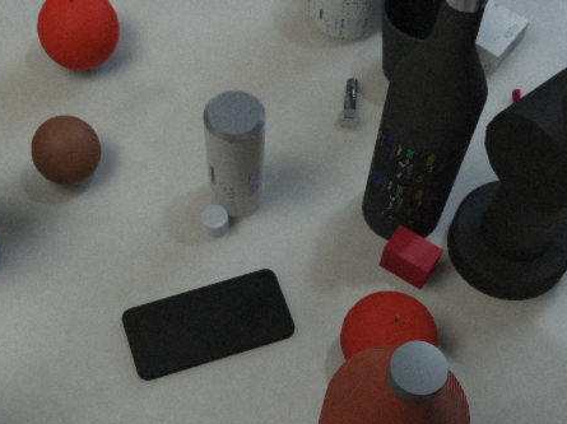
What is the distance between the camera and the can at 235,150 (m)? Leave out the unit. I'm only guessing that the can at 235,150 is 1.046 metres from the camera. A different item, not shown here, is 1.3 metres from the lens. 0.75
